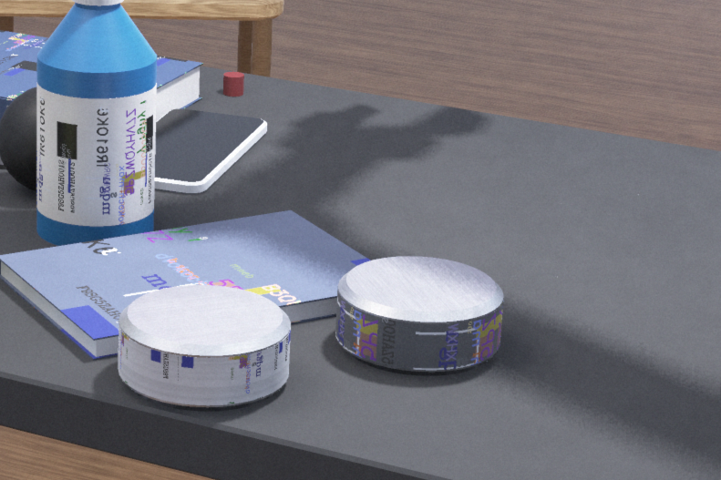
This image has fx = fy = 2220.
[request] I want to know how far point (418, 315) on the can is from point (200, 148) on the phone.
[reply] 35.2 centimeters
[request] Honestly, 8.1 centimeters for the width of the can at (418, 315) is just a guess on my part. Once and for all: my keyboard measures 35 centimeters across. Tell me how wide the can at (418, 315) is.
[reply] 8.3 centimeters
